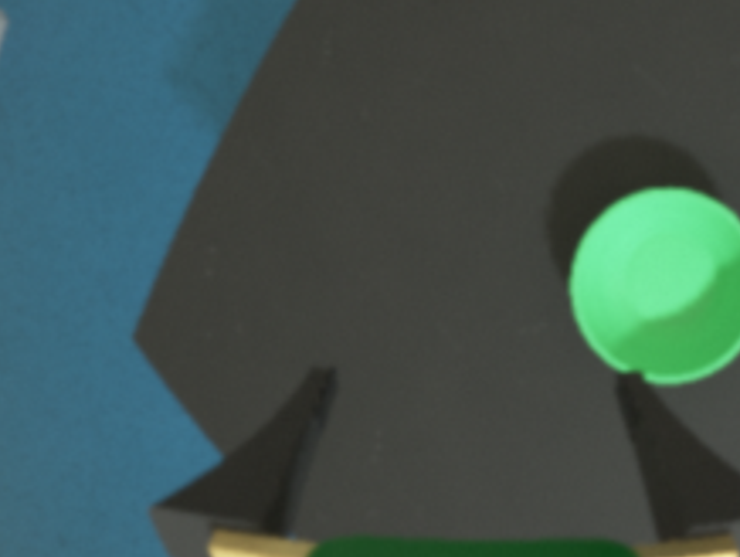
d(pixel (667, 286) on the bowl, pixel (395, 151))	214 mm
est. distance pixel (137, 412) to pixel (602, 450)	1804 mm
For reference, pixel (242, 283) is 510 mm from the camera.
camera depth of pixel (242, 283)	510 mm
